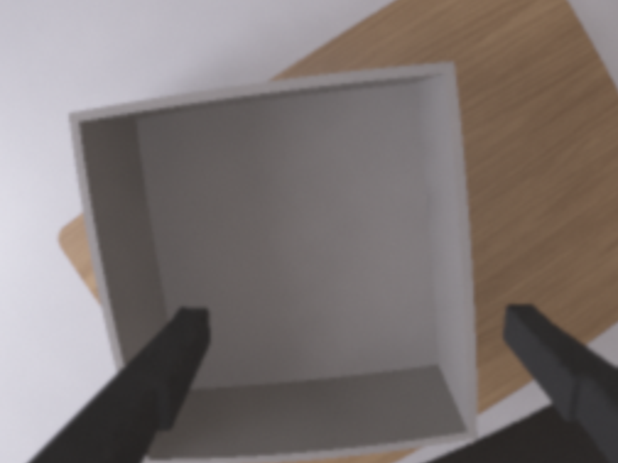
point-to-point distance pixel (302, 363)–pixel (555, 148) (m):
0.183
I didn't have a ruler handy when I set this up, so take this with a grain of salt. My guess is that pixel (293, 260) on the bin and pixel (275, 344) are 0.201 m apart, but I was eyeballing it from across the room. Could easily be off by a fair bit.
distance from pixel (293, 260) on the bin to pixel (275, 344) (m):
0.049
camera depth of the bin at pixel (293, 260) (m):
0.306
